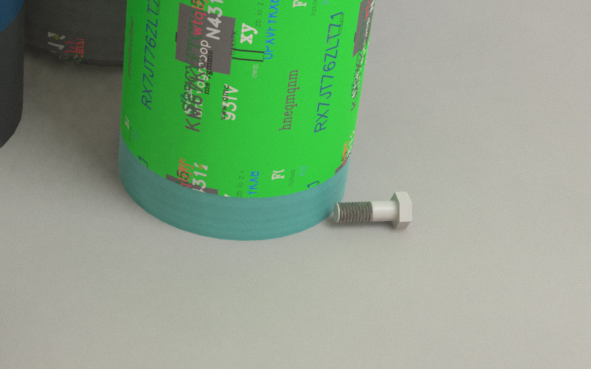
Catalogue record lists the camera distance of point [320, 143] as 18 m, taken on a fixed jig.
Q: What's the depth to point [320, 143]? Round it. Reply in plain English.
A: That 18 m doesn't fit this picture. I'd estimate 18 inches.
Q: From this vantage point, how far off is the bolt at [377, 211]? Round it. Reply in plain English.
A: That's 18 inches.
